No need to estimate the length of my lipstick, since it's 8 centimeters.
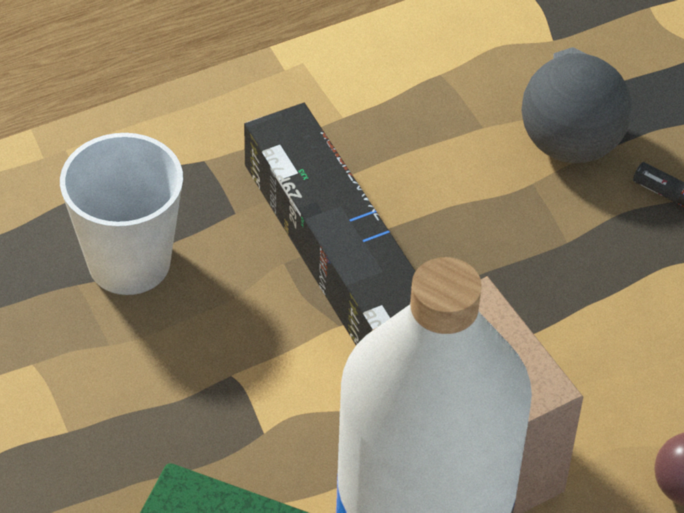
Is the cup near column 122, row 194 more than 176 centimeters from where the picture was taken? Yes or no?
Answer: no
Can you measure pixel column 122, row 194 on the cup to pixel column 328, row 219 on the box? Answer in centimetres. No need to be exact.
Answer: 13
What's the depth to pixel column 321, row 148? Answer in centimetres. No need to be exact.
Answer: 129
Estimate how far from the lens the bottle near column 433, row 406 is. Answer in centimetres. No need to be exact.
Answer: 91
